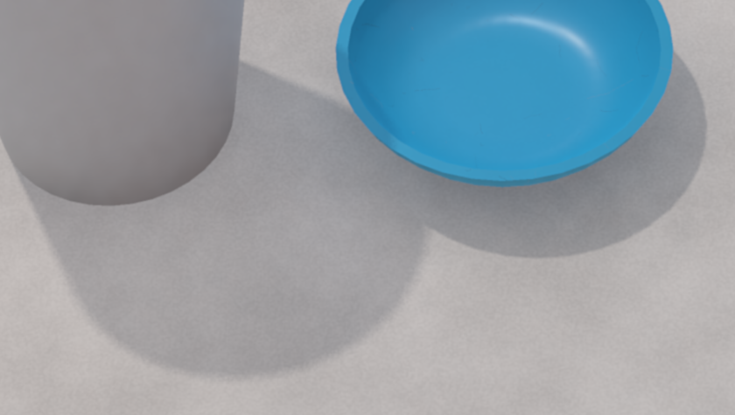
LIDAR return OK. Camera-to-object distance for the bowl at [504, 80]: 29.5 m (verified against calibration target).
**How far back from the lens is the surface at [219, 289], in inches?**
28.3 inches.

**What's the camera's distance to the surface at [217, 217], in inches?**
28.8 inches.

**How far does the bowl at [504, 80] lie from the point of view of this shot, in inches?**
Roughly 29.5 inches. The 29.5 m figure must have the wrong number or unit.

